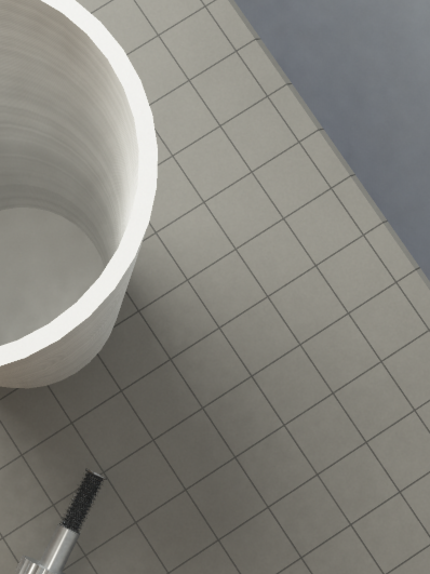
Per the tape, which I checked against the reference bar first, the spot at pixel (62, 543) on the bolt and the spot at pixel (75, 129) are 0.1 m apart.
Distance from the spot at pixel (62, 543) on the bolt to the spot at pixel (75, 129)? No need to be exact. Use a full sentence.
The distance from the spot at pixel (62, 543) on the bolt to the spot at pixel (75, 129) is 0.1 m.
